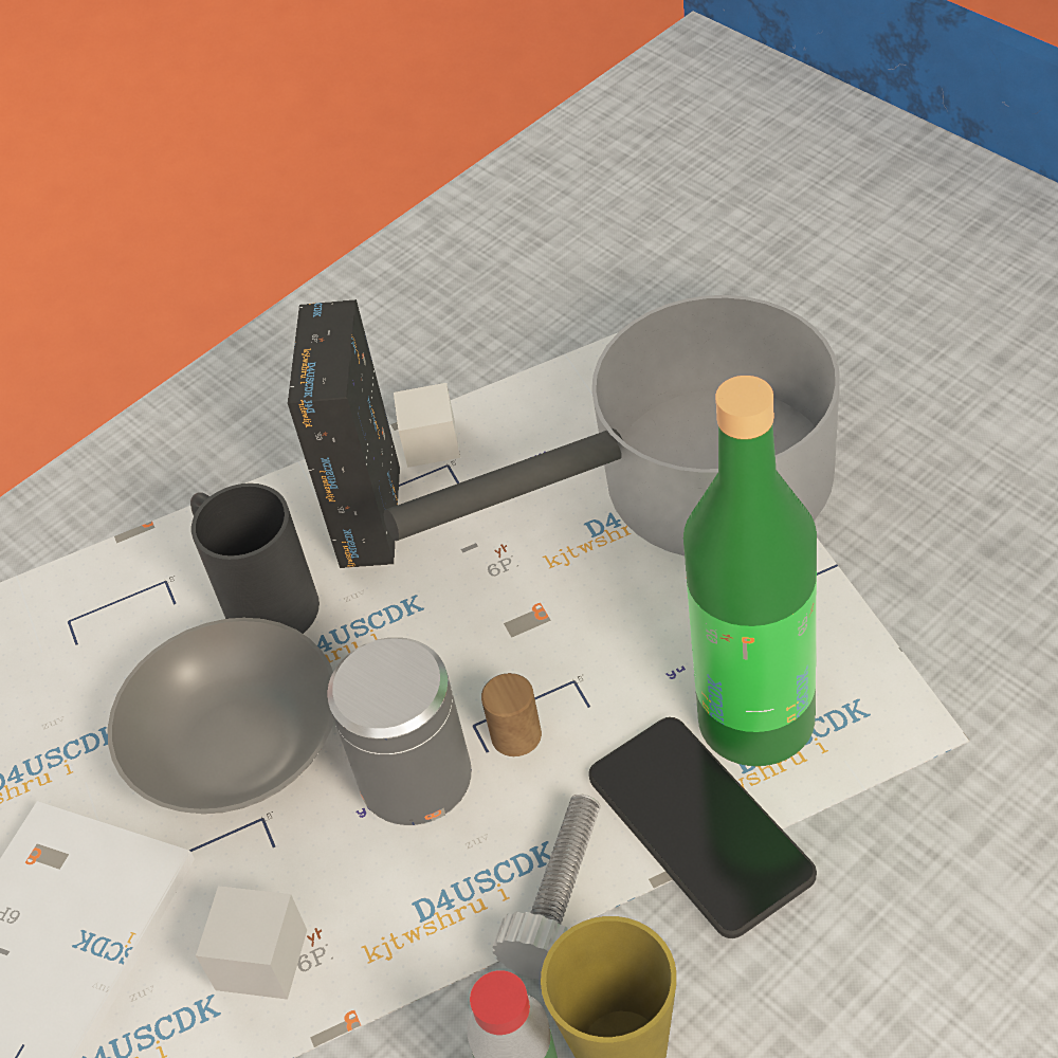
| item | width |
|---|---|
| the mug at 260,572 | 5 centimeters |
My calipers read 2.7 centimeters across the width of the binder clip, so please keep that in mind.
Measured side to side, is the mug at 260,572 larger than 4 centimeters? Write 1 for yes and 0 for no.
1
